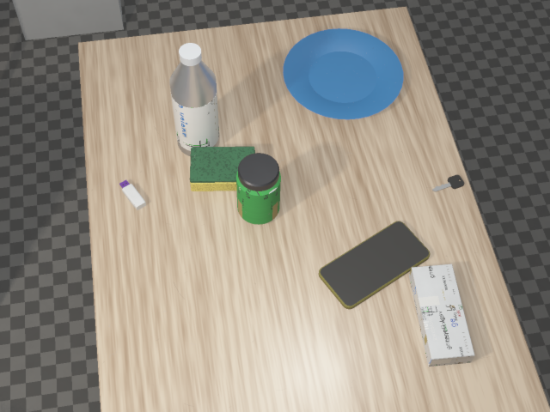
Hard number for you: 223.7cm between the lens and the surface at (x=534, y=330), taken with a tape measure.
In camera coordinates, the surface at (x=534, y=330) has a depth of 223.7cm.
